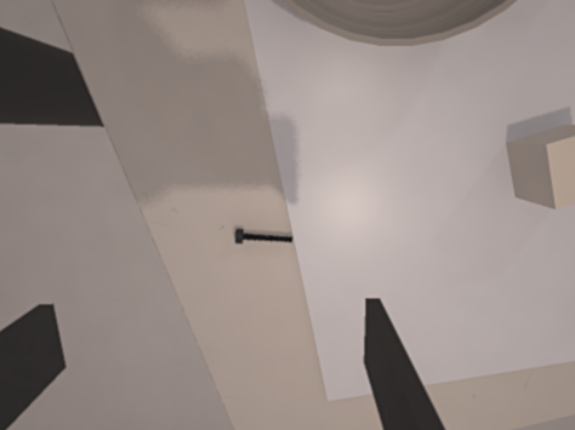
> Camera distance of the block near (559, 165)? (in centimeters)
16.7
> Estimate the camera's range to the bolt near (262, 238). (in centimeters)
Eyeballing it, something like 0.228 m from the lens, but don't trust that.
21.1
